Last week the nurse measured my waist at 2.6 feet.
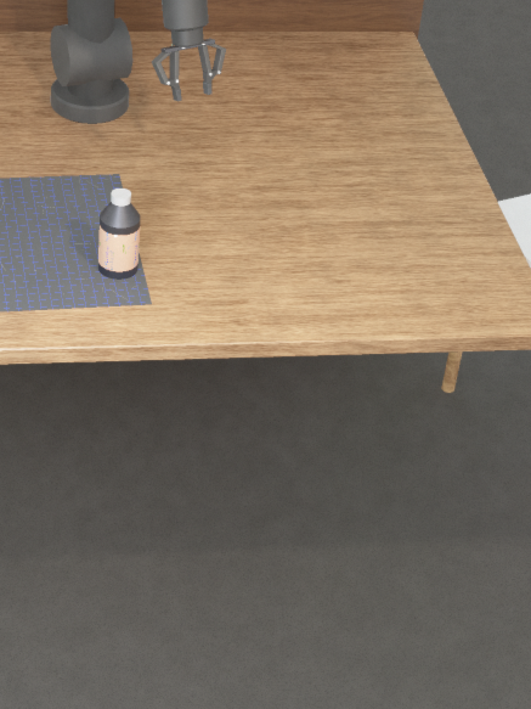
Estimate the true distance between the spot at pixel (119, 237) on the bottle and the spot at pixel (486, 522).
3.8 feet.
